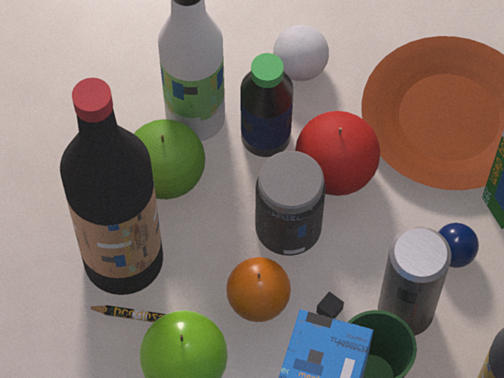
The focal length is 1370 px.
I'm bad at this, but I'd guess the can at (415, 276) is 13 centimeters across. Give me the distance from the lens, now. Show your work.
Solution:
Real size ~ 5.1 cm
Edges: (385, 270), (442, 288)
Size in pixels = sqrt((442 - 385)**2 + (288 - 270)**2) = 60 px
Distance from the camera = focal length * real size / size in pixels = 1370 * 5.1 / 60 = 116.4 cm
